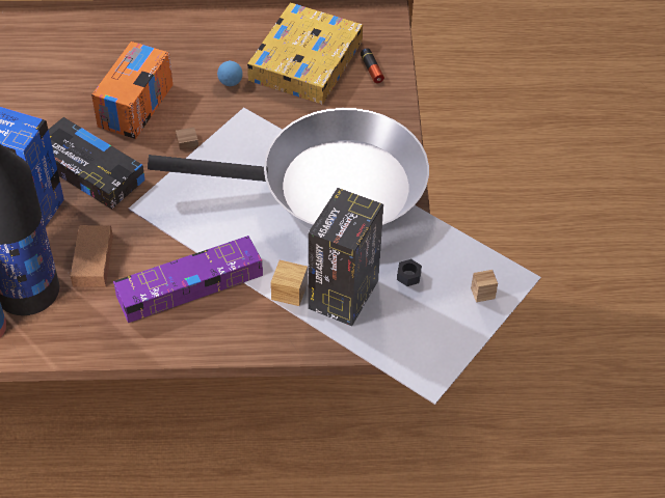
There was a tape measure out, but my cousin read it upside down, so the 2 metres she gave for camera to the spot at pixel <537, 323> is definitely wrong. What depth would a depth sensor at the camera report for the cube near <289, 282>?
1.74 metres
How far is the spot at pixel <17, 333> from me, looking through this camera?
1.74 metres
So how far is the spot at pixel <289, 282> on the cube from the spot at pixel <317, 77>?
0.41 metres
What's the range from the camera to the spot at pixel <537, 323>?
2.76 metres
